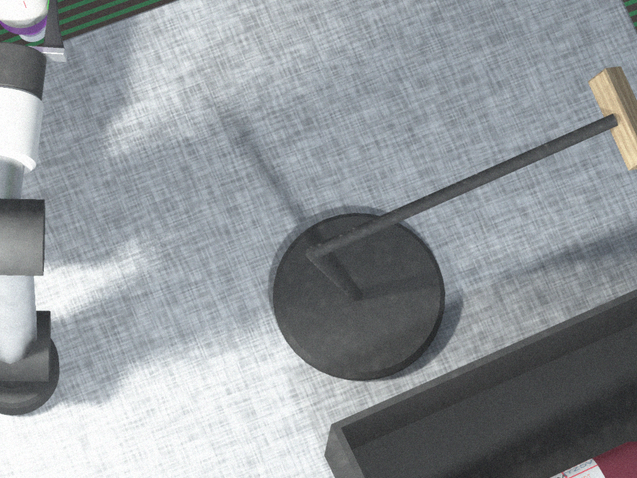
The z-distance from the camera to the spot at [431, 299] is 3.4 metres.
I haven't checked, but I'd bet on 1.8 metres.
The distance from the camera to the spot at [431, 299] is 3.4 metres.
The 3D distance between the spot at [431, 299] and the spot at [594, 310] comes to 0.2 metres.
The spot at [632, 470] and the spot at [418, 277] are 0.3 metres apart.
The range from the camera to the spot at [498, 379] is 3.3 metres.
